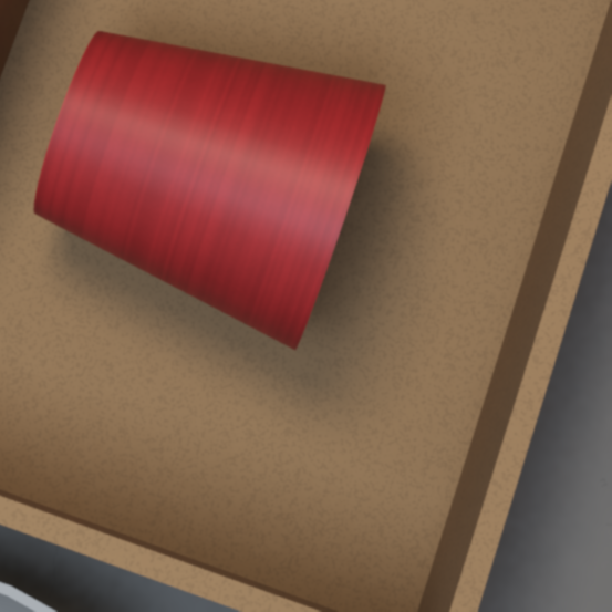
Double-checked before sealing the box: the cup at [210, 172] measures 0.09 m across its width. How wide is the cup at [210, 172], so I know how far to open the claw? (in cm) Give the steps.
Actual size ≈ 9.0 cm (given)
There's nothing to calculate: the width is 9.0 cm.
